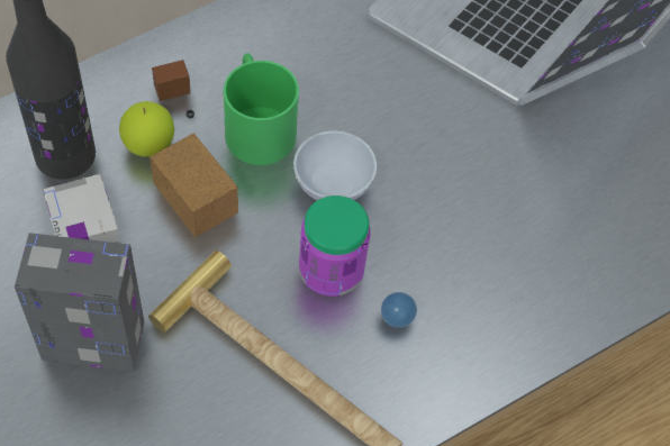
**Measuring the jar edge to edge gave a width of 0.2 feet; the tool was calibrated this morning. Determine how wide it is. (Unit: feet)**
0.2 feet

